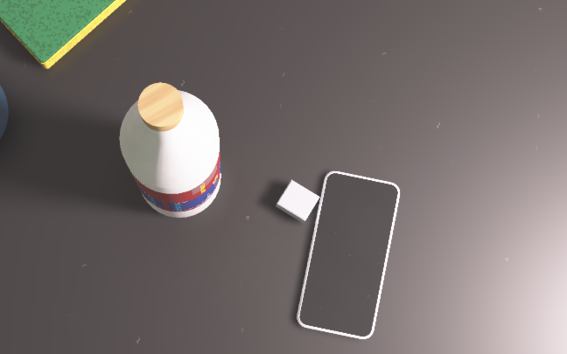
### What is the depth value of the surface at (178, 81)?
1095 millimetres

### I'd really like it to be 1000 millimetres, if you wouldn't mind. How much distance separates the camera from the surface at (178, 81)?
1095 millimetres

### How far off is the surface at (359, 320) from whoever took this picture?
1059 millimetres

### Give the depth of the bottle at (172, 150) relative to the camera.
851 millimetres

